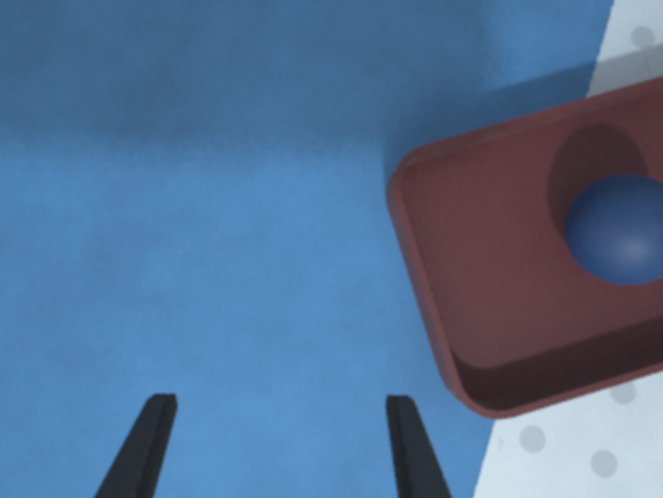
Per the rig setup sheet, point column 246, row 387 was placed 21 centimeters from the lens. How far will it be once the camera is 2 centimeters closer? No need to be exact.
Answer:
19 centimeters
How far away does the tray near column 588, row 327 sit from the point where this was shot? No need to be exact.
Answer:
21 centimeters
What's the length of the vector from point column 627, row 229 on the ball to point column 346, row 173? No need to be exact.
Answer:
10 centimeters
